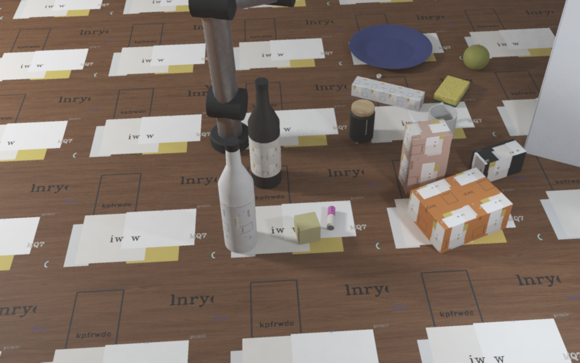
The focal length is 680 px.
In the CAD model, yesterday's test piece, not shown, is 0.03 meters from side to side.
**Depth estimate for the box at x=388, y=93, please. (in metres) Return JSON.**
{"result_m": 1.95}

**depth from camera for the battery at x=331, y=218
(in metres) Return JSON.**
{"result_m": 1.62}

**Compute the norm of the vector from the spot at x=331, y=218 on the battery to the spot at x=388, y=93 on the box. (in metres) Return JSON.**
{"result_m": 0.5}

